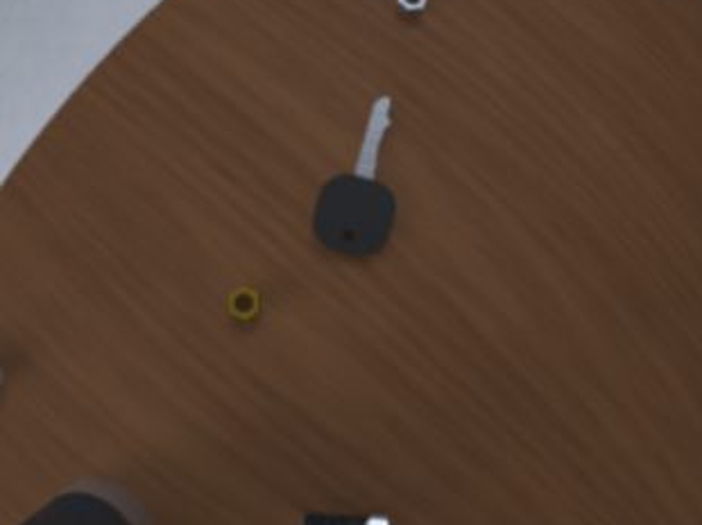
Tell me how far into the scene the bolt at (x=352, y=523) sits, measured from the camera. 15.7 cm
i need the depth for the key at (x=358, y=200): 17 cm
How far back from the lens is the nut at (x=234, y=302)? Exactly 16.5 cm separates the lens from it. 16.5 cm
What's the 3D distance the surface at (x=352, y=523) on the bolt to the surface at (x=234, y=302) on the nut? 8.7 cm
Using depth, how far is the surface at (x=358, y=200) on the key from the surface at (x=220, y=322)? 6.3 cm
